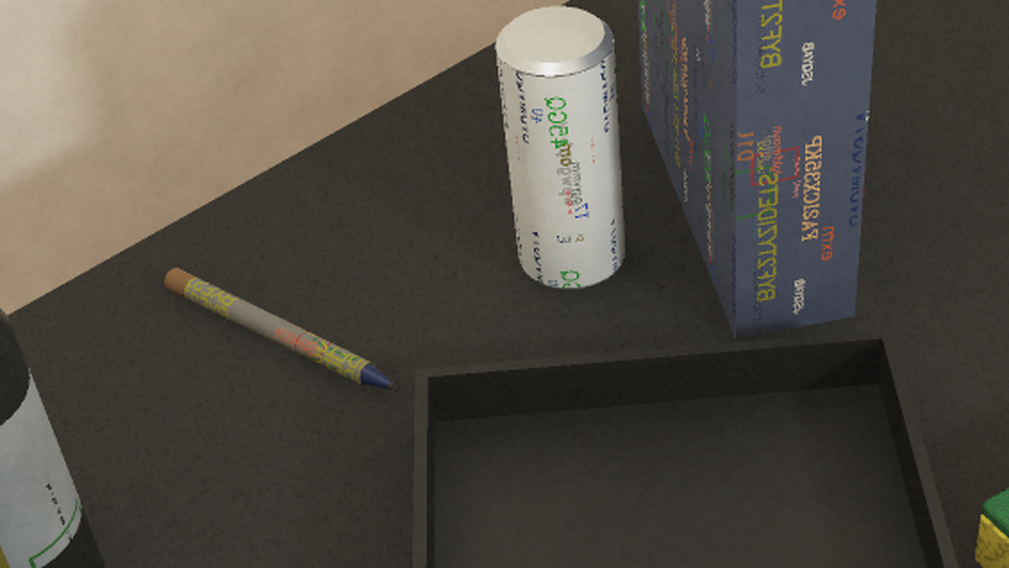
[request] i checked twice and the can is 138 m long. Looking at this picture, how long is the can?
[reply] Roughly 138 mm. The 138 m figure must have the wrong number or unit.
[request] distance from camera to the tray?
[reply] 721 mm.
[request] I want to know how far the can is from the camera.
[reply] 785 mm.
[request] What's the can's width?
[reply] 51 mm.
